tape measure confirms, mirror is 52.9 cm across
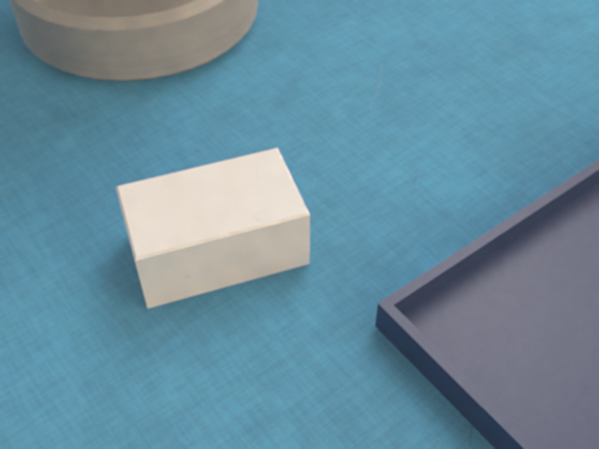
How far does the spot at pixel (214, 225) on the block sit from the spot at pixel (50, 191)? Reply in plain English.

Straight line: 9 cm.

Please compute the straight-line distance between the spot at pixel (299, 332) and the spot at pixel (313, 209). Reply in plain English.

I get 5.9 cm.

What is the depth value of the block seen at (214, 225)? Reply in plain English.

It's roughly 25.8 cm from the lens.

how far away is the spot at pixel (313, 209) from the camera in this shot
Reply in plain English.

The camera is 30.2 cm from the spot at pixel (313, 209).

